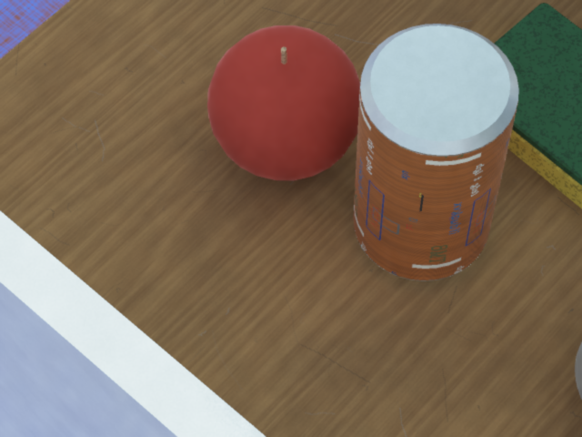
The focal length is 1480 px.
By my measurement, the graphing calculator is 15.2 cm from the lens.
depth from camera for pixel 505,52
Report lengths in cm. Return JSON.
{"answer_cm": 74.1}

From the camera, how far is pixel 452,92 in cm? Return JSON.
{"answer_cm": 61.3}

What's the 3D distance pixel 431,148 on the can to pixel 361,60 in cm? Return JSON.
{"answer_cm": 17.6}

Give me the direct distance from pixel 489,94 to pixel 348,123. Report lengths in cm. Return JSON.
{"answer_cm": 10}

